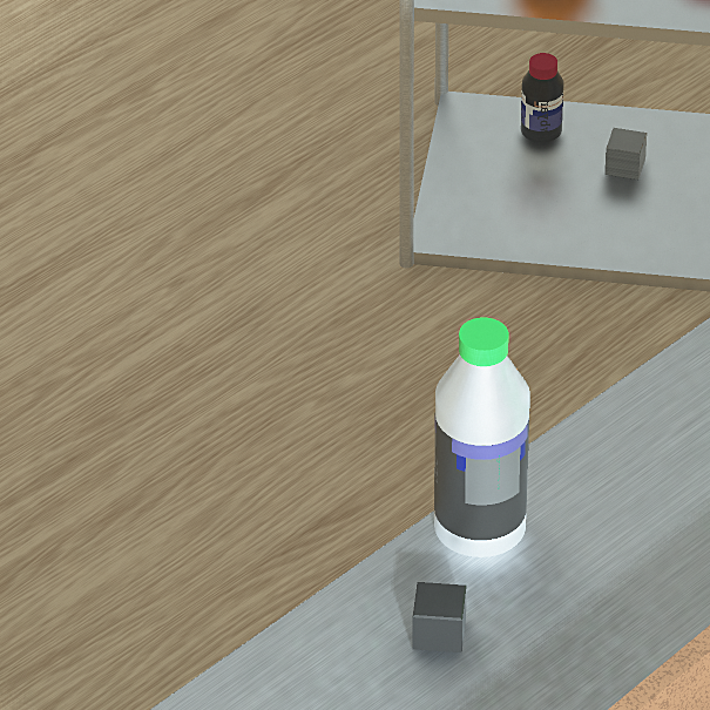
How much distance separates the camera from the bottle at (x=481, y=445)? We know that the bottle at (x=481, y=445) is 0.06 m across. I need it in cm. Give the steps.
Actual size = 6.0 cm (from the question)
Opposite edges: (434, 436), (528, 438)
Apparent size = √((528 − 434)² + (438 − 436)²) = 94 px
Focal length ≈ 3780 px
Distance = focal length × actual size ÷ apparent size = 3780 × 6.0 ÷ 94 = 241.3 cm
